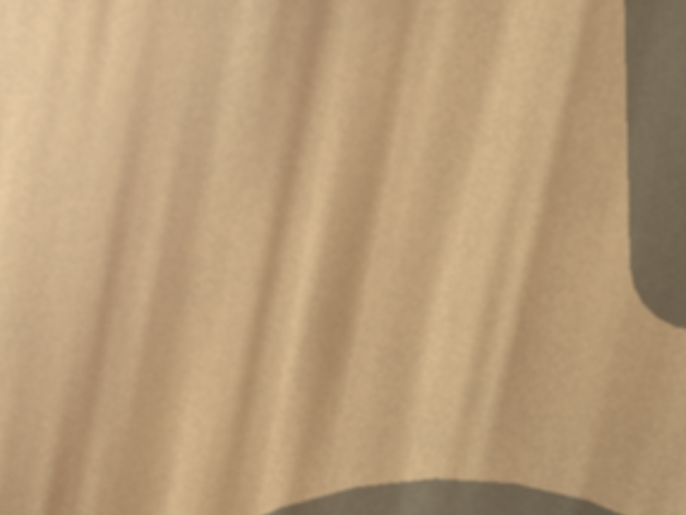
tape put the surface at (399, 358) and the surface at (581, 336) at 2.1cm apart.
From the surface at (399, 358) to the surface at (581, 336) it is 2.1cm.
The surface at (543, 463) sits 17cm from the camera.
